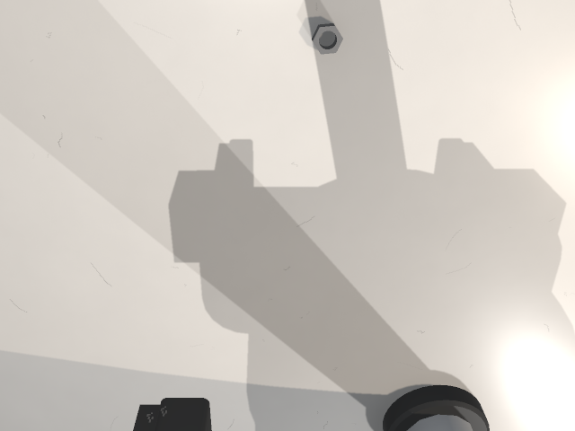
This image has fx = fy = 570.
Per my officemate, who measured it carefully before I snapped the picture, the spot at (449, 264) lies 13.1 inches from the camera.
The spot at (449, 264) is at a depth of 13.1 inches.
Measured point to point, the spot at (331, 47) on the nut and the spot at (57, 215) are 6.7 inches apart.
